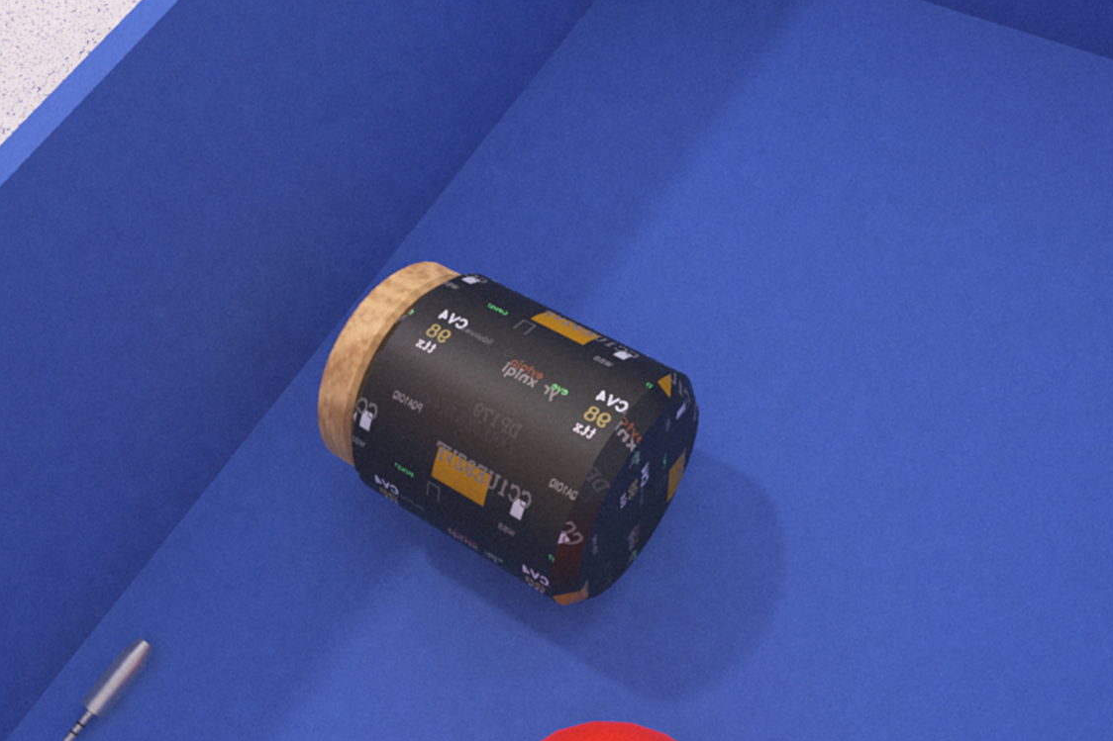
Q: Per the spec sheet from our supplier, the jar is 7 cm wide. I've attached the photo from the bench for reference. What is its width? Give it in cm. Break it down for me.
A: Physical size ≈ 7.0 cm (from the question)
There's nothing to calculate: the width is 7.0 cm.
